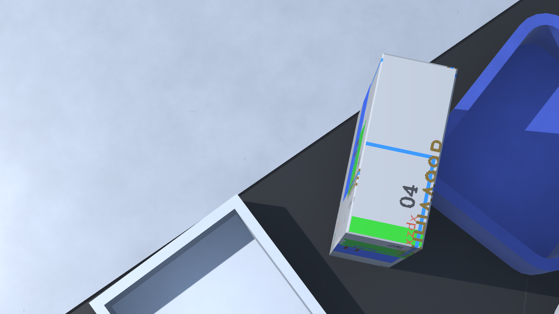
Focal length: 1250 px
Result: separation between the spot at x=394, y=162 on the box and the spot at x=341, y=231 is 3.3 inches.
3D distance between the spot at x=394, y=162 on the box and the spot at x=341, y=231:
3.3 inches
